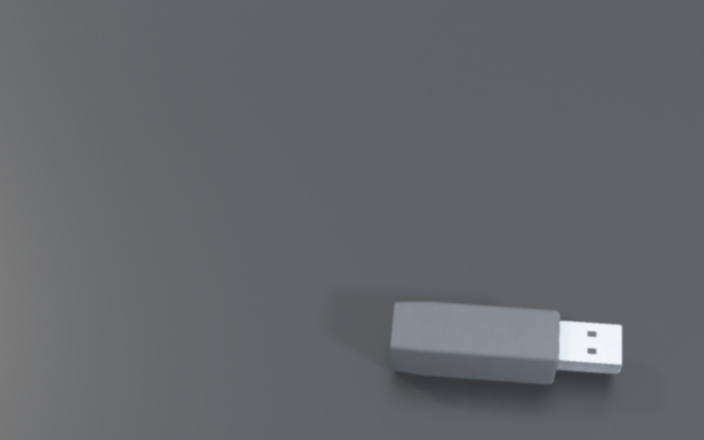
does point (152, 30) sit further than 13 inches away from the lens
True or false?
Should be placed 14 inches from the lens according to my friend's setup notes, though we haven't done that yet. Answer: false
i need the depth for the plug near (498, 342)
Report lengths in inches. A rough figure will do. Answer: roughly 9 inches
